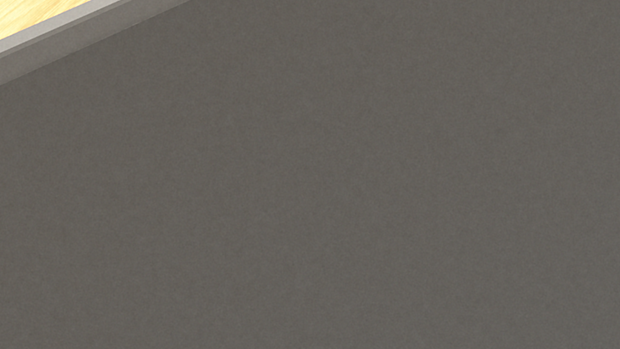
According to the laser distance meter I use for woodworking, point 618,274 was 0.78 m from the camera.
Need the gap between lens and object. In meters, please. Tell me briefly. I'll go with the given 0.78 m.
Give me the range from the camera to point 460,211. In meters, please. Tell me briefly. The depth is 0.691 m.
